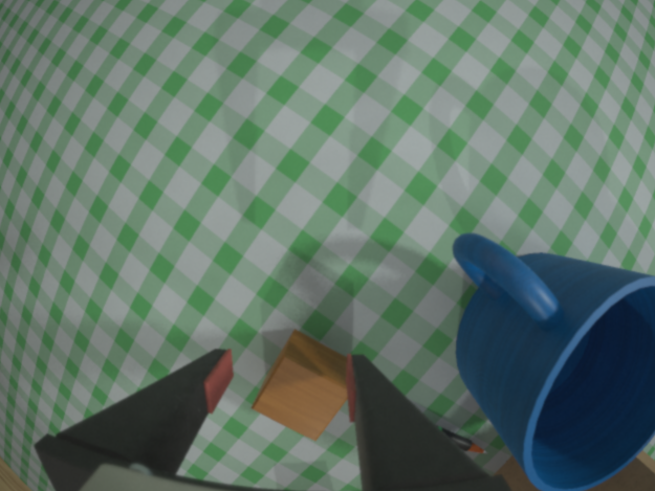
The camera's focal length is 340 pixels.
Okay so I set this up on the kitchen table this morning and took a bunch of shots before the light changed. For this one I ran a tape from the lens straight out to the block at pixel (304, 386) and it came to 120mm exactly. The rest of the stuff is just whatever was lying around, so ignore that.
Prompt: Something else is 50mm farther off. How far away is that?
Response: It works out to 170mm.

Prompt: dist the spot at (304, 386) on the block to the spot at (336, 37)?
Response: It comes to 152mm.

